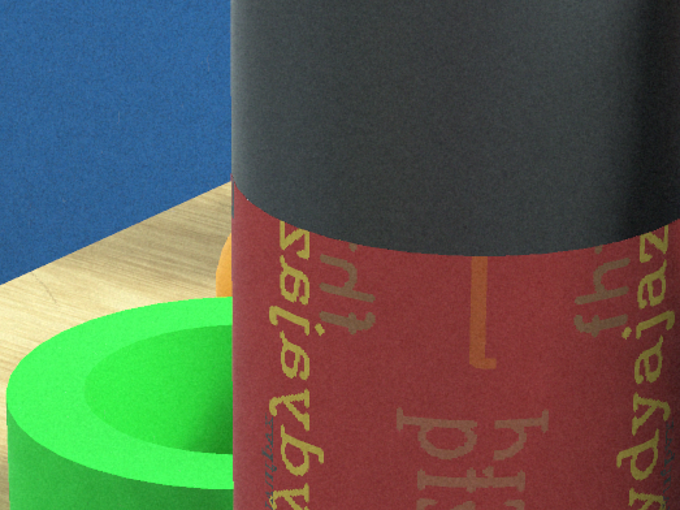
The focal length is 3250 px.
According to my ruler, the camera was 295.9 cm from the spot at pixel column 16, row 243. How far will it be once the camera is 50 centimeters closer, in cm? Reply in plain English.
That comes to 245.9 centimeters.

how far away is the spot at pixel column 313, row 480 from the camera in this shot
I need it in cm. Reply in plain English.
Relative to the camera, the spot at pixel column 313, row 480 sits at a depth of 58.5 centimeters.

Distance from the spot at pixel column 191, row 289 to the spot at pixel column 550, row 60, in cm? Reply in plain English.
Taking depth into account, the spot at pixel column 550, row 60 and the spot at pixel column 191, row 289 are 41.6 centimeters apart.

